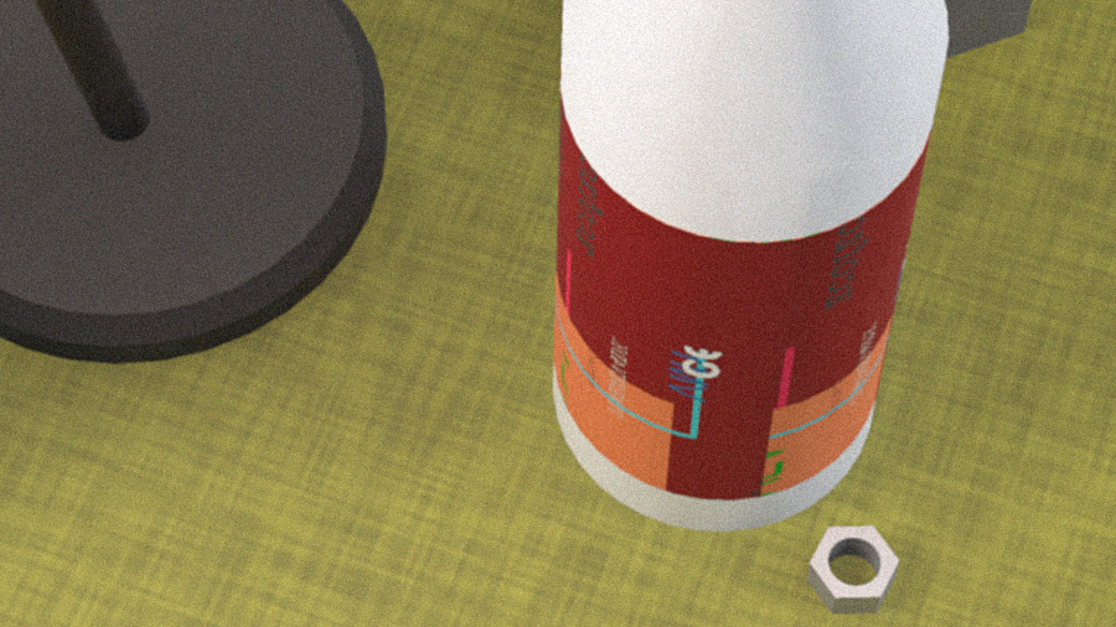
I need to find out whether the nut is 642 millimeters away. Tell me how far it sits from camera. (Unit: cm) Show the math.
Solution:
Physical size ≈ 1.8 cm
Endpoints: (809, 570), (895, 570)
Apparent size = 895 − 809 = 86 px
Focal length ≈ 3200 px
Distance from the camera = focal length × physical size ÷ apparent size = 3200 × 1.8 ÷ 86 = 67.0 cm
